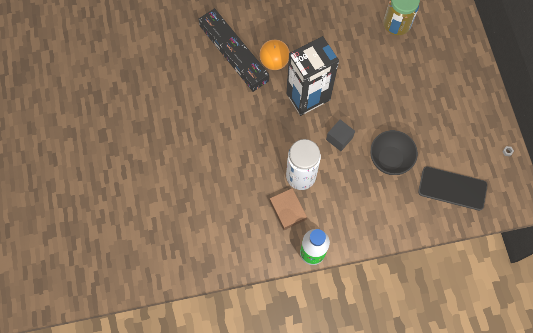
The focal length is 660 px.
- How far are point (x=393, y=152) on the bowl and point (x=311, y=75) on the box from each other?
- about 0.28 meters
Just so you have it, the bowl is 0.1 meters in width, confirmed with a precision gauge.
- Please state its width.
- 0.1 meters
